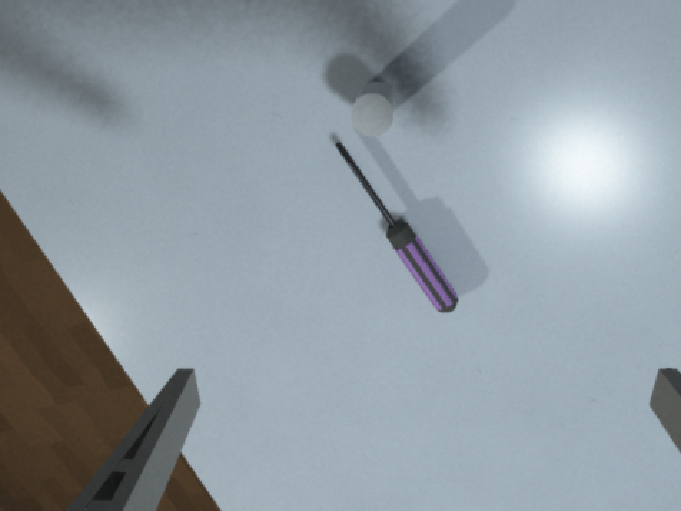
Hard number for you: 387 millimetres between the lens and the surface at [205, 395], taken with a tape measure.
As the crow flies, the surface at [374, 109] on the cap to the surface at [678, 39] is 153 millimetres.
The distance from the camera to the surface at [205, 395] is 387 millimetres.
